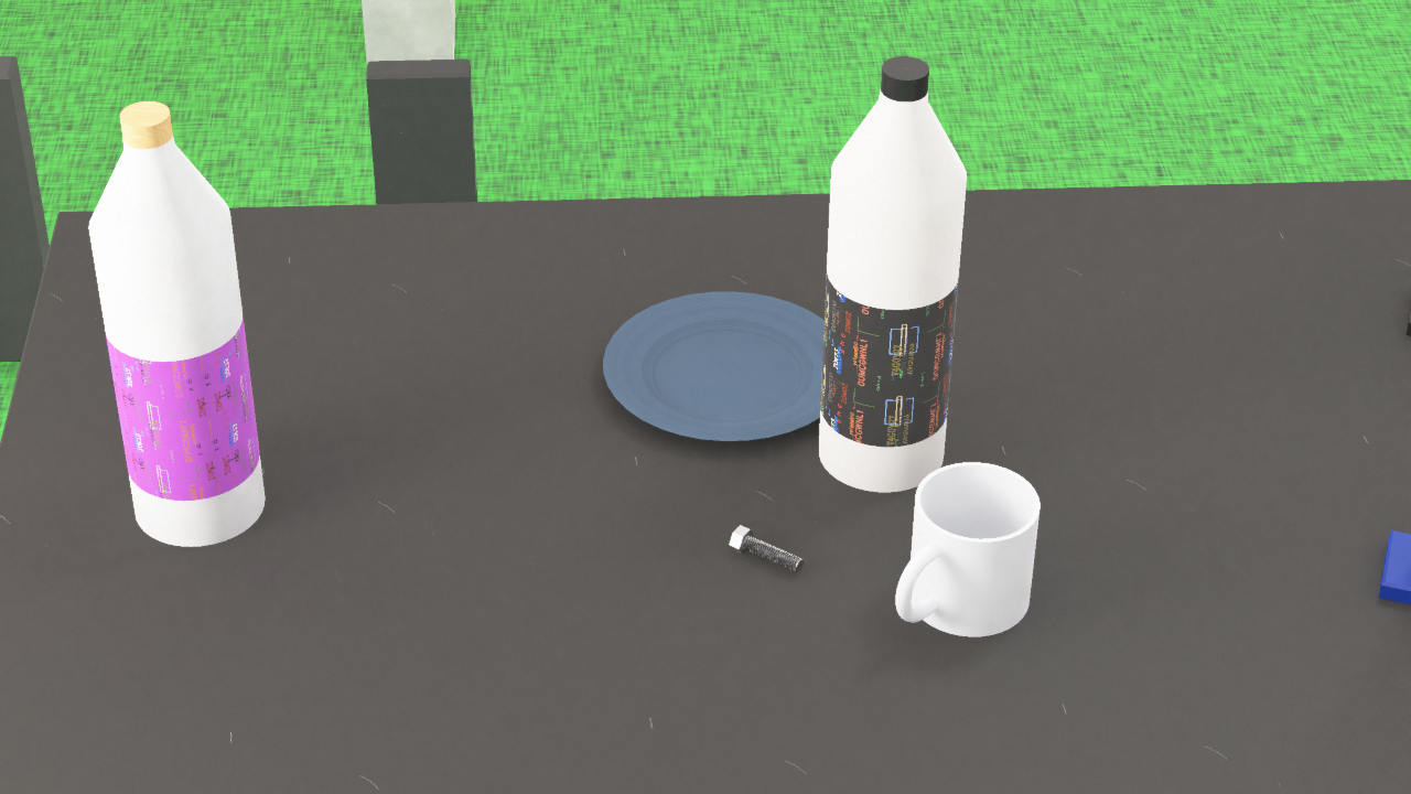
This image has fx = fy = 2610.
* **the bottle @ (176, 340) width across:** 0.09 m
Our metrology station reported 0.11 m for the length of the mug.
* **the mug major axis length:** 0.11 m
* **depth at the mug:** 1.61 m
